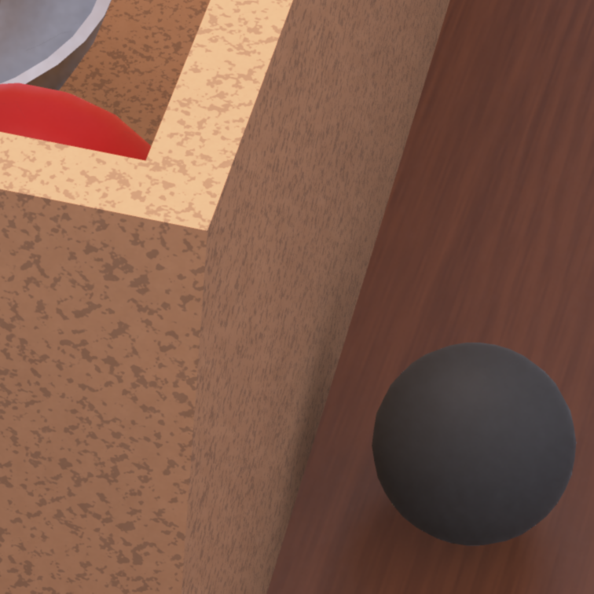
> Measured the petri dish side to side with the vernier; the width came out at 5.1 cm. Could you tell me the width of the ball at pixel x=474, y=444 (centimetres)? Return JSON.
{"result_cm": 3.9}
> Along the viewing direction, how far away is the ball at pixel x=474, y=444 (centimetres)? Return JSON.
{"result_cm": 60.3}
